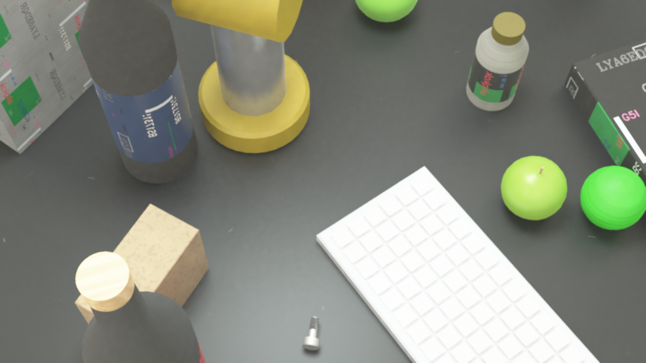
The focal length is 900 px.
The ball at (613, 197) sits 813 millimetres from the camera.
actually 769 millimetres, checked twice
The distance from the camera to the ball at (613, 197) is 769 millimetres.
